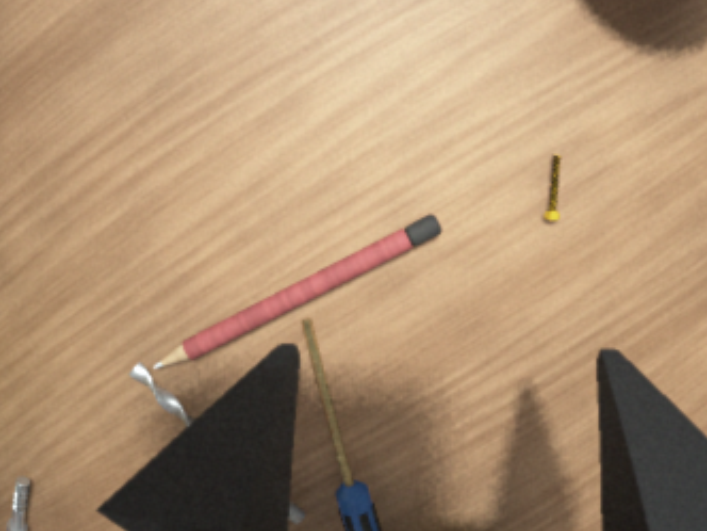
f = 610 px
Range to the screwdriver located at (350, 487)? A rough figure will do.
Measured from the camera, the screwdriver located at (350, 487) is 8 inches away.
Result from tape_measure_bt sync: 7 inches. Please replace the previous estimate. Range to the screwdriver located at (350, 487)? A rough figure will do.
The range from the camera to the screwdriver located at (350, 487) is 7 inches.
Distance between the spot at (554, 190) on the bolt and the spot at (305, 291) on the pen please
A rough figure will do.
The vector from the spot at (554, 190) on the bolt to the spot at (305, 291) on the pen has a length of 3 inches.
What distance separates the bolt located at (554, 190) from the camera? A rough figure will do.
The camera depth at the bolt located at (554, 190) is 6 inches.
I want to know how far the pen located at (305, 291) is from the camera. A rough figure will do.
In camera coordinates, the pen located at (305, 291) has a depth of 7 inches.
